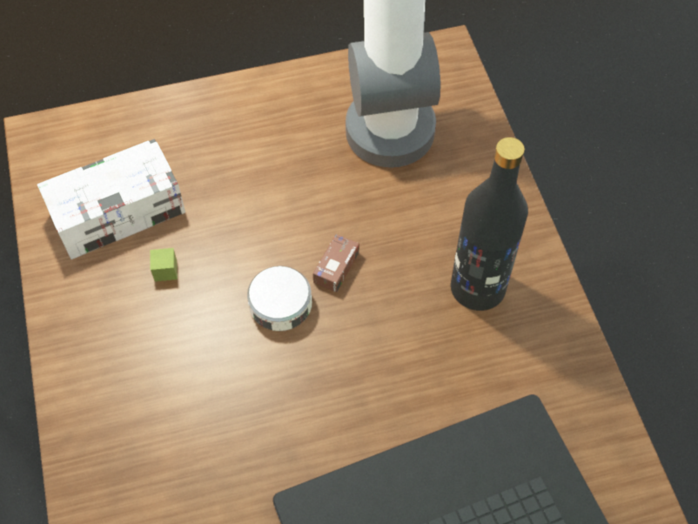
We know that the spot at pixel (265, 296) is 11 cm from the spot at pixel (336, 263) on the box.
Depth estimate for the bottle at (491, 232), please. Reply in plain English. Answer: It's 113.8 cm away.
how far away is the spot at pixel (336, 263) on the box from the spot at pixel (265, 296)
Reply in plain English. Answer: You said it's 11 cm.
